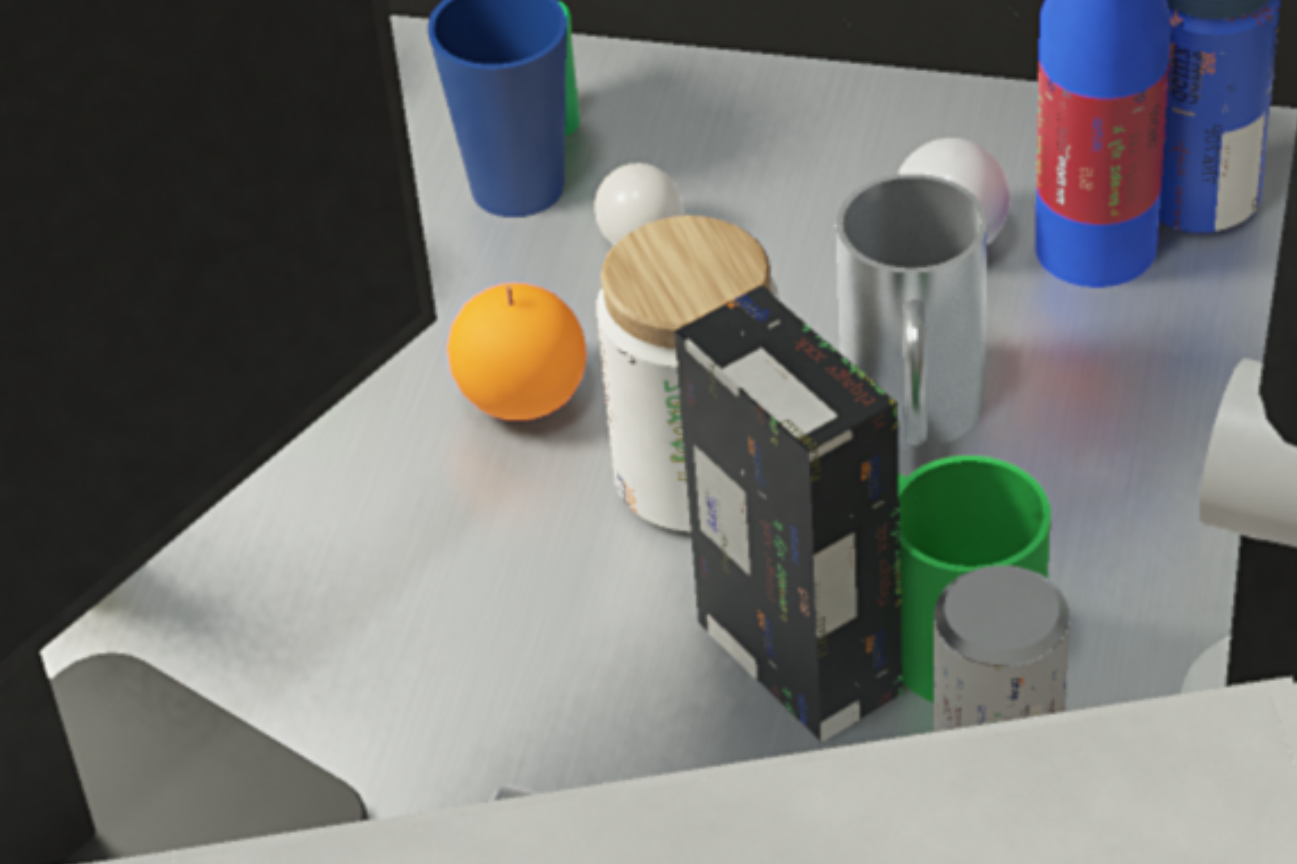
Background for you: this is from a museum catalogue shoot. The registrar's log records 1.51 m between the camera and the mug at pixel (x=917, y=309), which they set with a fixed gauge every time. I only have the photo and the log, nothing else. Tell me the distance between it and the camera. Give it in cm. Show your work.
Depth = 151.0 cm (given)
Answer: 151.0 cm
